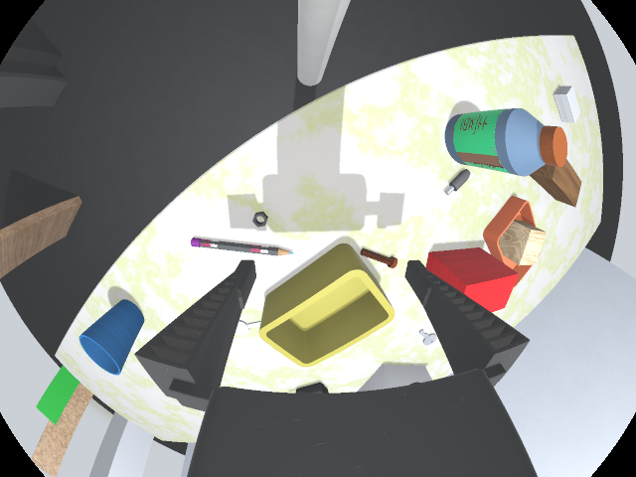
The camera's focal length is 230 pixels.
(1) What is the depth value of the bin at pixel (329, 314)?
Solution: Around 260 mm.
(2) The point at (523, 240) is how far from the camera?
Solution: Looks like 203 mm.
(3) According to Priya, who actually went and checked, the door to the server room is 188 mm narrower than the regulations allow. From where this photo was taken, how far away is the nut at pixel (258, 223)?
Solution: Around 211 mm.
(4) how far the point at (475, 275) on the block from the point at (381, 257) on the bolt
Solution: 104 mm or so.
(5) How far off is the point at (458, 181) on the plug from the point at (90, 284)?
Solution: 1756 mm or so.
